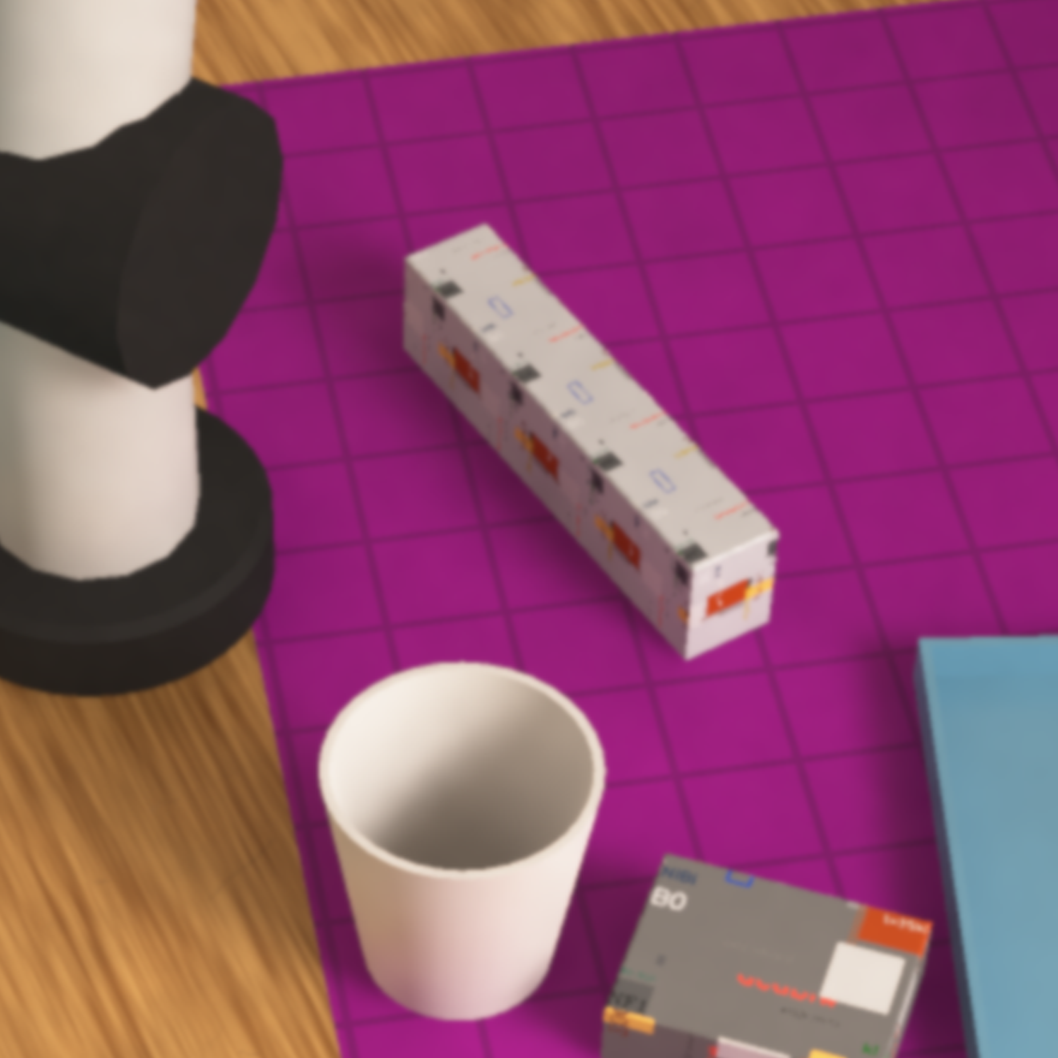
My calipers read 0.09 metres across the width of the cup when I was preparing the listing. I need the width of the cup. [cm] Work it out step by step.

Actual size = 9.0 cm (from the question)
No estimate is needed, so the answer is 9.0 cm.
